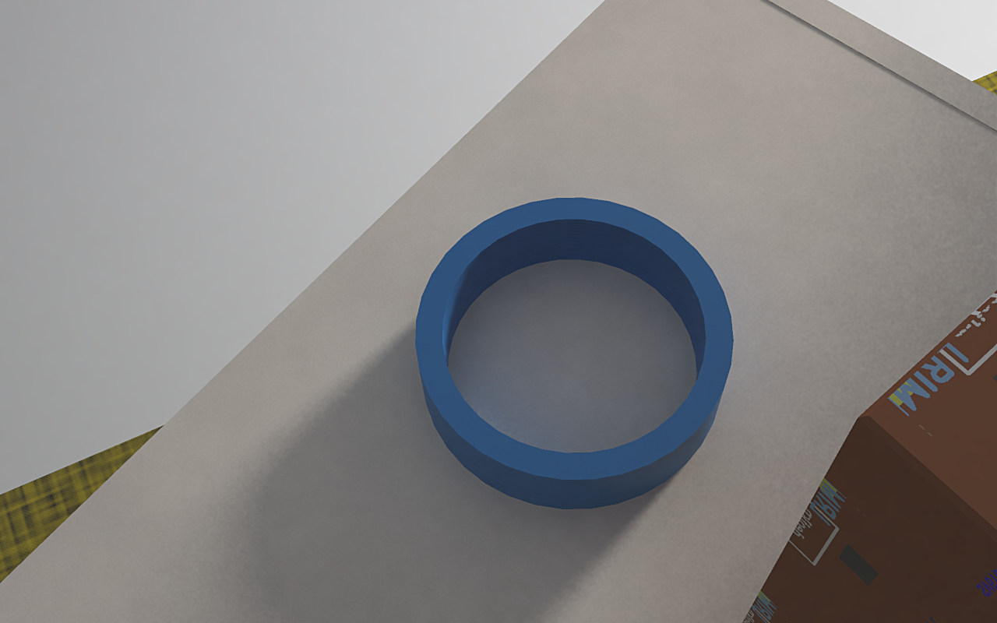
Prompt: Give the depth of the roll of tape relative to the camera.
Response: Close to 15.2 in.

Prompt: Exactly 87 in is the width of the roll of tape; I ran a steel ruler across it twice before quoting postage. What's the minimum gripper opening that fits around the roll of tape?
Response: About 3.5 in, going by the photo. Is 87 in a typo?

